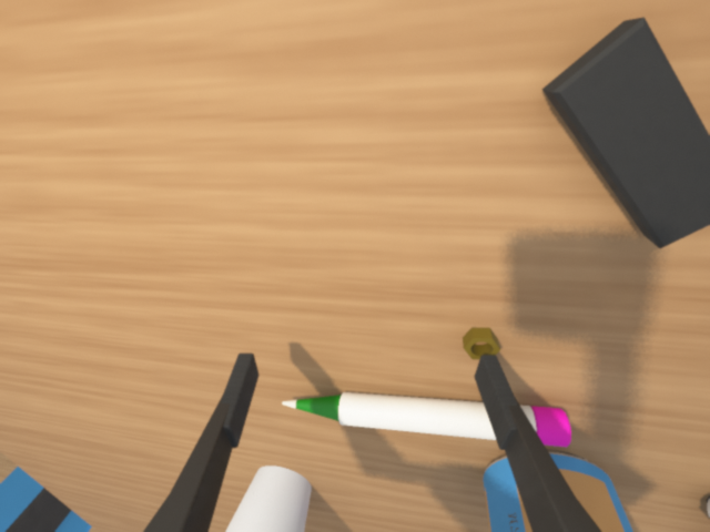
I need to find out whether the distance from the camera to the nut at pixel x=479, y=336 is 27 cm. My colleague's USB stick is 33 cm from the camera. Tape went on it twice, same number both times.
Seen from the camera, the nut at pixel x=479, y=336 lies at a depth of 13 cm.
